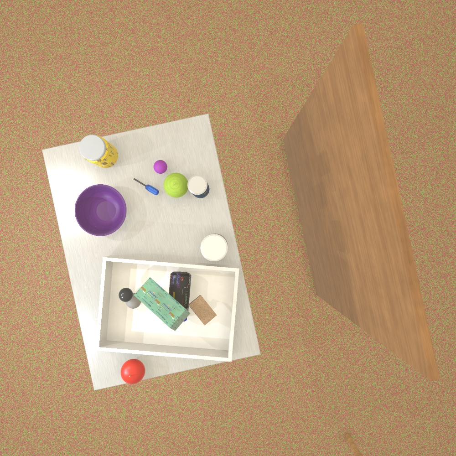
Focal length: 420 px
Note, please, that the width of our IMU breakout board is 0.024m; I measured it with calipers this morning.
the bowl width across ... 0.144m
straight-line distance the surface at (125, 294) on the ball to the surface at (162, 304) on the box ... 0.13m
